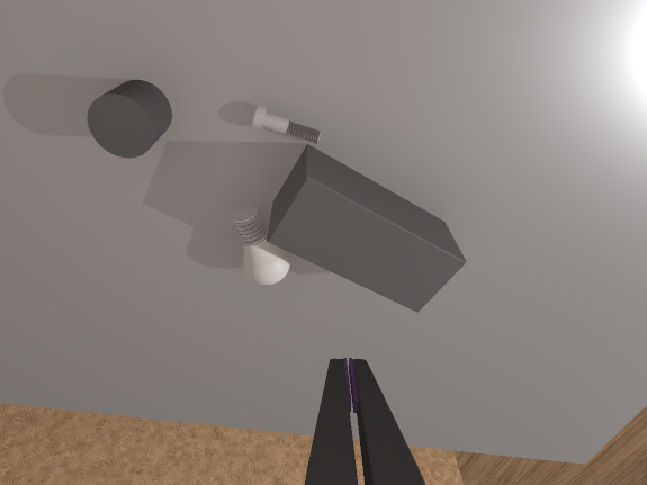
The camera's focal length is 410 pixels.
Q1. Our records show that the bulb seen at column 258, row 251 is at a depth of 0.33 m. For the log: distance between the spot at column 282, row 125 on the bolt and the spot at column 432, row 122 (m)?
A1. 0.11

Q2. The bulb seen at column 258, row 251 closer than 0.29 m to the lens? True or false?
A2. False.

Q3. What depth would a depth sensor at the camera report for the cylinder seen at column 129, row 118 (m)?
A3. 0.26

